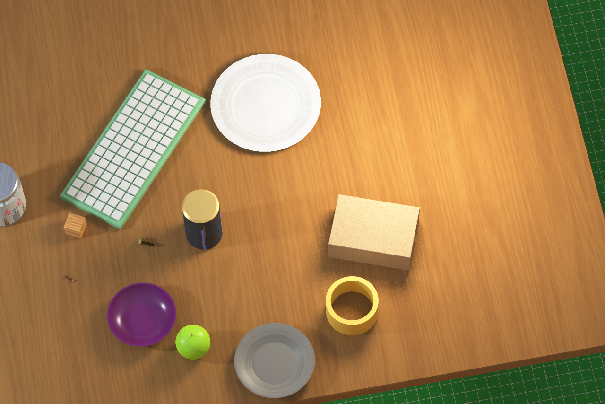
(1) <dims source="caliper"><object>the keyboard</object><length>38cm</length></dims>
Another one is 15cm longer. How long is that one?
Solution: 53cm
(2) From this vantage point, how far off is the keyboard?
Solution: 567cm
